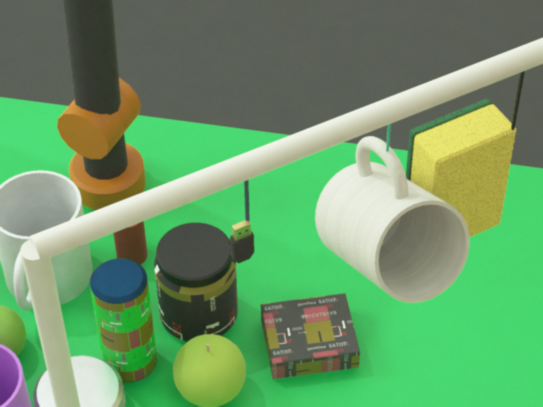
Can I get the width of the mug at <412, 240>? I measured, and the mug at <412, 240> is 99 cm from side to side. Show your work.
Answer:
99 cm can't be right, so I'll go by the picture.
Distance: about 96.9 cm
Edges: (359, 272), (423, 189)
Apparent size = sqrt((423 - 359)^2 + (272 - 189)^2) = 105 px
Focal length: about 1370 px
True size = distance * apparent size / focal length = 96.9 * 105 / 1370 = 7.4 cm
